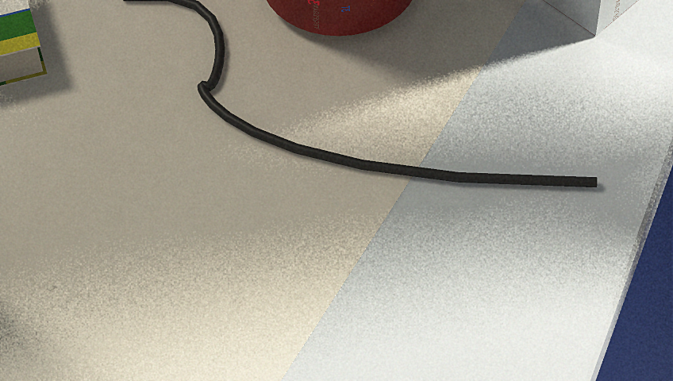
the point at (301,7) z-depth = 78.9 centimeters.
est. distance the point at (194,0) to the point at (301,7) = 5.6 centimeters.
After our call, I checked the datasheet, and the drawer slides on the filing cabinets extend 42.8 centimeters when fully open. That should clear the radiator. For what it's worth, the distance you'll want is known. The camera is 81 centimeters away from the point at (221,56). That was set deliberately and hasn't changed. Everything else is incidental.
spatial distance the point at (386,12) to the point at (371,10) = 1 centimeter.
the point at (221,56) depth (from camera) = 81 centimeters.
